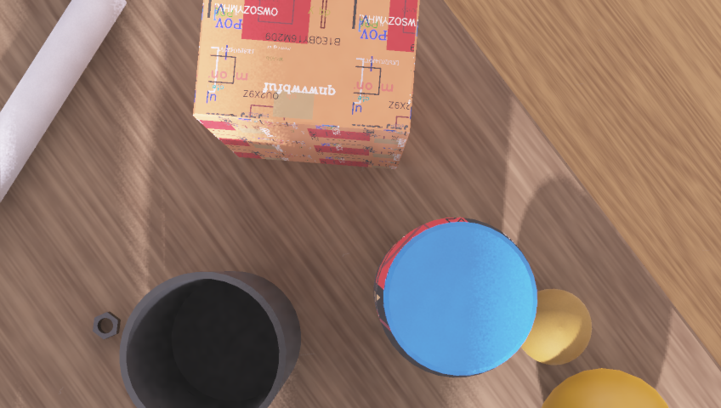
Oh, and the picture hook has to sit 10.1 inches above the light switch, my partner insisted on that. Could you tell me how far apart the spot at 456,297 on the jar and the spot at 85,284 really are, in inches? 9.4 inches
